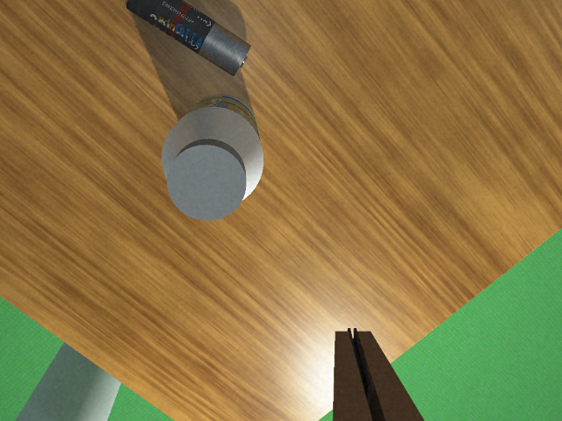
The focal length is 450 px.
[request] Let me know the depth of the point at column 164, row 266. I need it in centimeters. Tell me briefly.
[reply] I'd say 32 cm.
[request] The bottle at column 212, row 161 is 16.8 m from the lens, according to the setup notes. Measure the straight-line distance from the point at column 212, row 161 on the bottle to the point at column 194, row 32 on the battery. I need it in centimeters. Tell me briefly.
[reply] Looks like 12 cm.
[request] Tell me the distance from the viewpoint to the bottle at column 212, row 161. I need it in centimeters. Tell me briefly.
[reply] About 16.8 cm, going by the photo. Is 16.8 m a typo?
